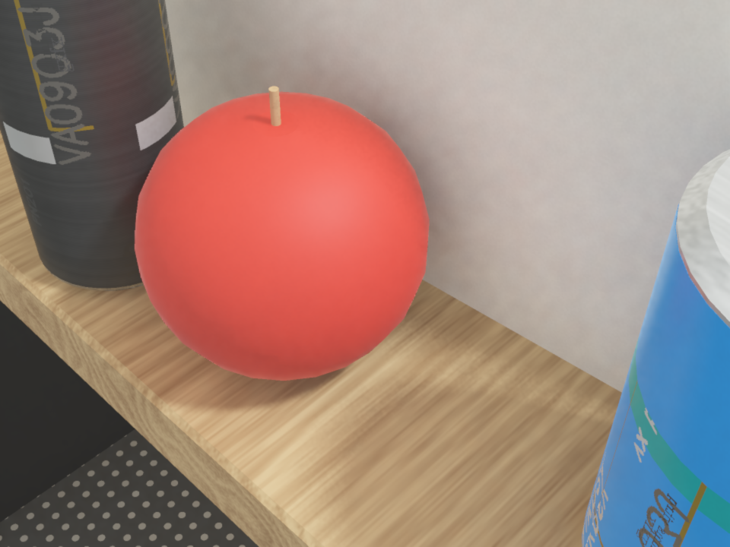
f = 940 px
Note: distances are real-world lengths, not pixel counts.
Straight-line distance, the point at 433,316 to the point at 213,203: 0.09 metres.
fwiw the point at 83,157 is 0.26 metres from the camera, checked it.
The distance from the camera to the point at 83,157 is 0.26 metres.
